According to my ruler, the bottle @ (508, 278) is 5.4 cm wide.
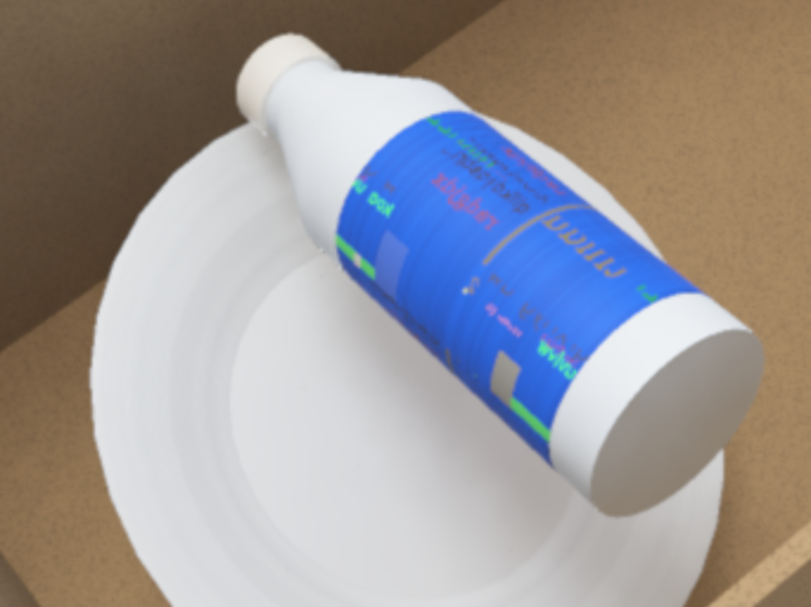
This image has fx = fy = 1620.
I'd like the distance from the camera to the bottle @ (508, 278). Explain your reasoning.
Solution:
Real size: about 5.4 cm (your figure)
Endpoints: (411, 333), (556, 177)
Size in the image = sqrt((556 - 411)^2 + (333 - 177)^2) = 213 px
Distance = focal length * real size / size in the image = 1620 * 5.4 / 213 = 41.1 cm
